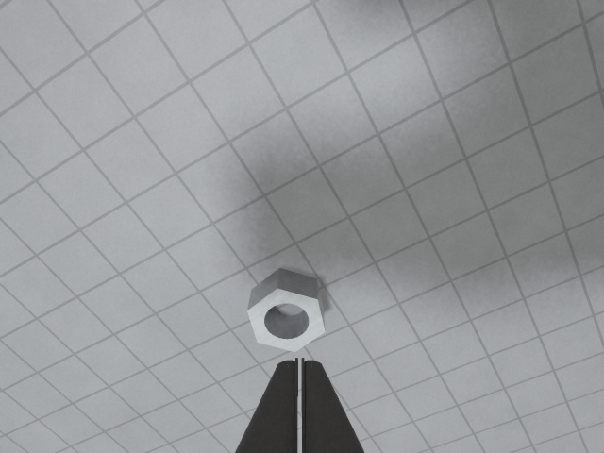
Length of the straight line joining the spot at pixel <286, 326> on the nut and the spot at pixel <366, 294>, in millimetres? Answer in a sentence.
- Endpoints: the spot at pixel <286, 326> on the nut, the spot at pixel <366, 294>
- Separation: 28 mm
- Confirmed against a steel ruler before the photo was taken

It comes to 28 mm.

